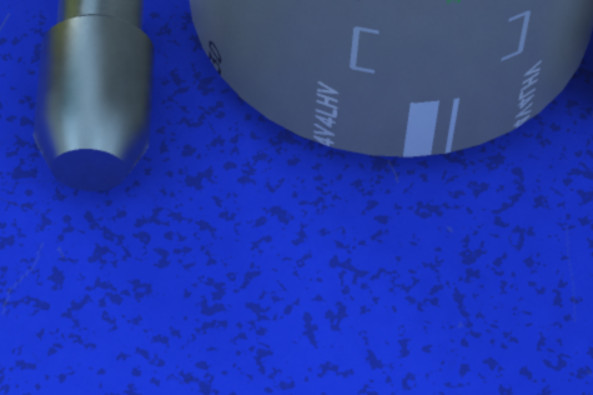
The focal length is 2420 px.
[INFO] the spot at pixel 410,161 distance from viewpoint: 0.441 metres
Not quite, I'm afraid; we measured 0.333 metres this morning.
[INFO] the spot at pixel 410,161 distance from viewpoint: 0.333 metres
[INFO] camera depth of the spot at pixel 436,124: 0.322 metres
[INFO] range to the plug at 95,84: 0.319 metres
